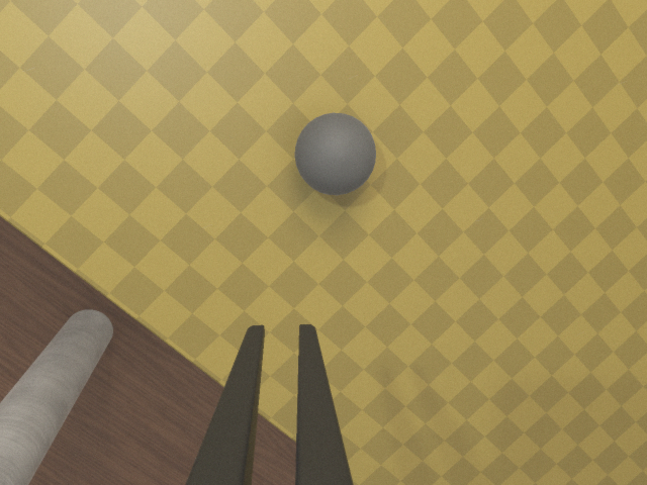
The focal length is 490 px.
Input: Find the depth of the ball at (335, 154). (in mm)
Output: It's 315 mm away.
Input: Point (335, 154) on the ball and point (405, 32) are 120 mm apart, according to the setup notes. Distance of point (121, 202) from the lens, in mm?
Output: Depth: 368 mm.
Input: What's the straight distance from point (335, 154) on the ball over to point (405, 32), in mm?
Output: Straight line: 120 mm.
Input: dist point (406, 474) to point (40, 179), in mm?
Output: 412 mm
